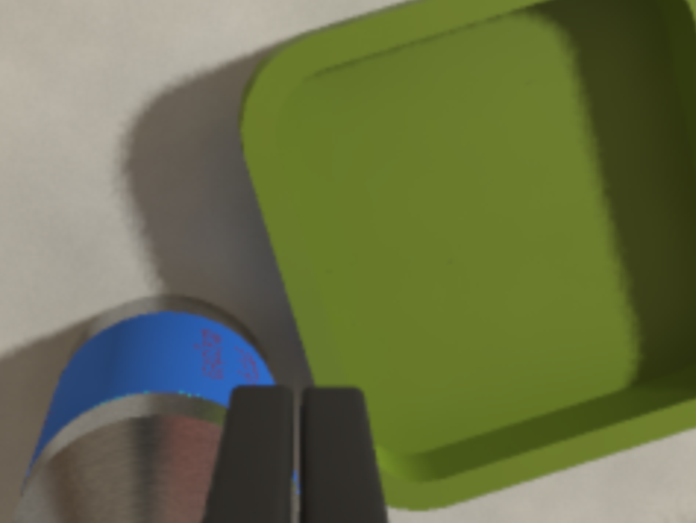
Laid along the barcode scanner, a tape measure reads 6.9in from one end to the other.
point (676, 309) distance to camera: 11.1in.
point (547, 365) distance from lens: 11in.
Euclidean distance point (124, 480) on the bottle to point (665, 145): 6.3in.
